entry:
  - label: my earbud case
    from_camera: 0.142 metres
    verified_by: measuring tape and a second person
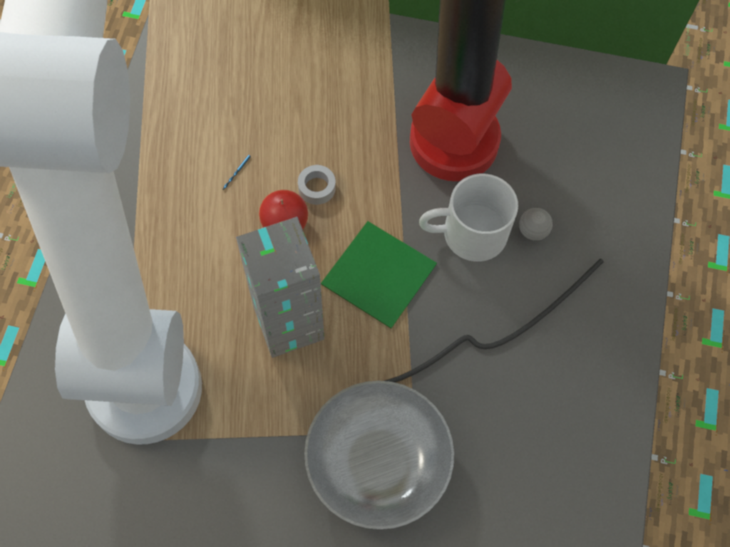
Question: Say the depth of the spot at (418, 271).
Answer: About 1.227 metres.

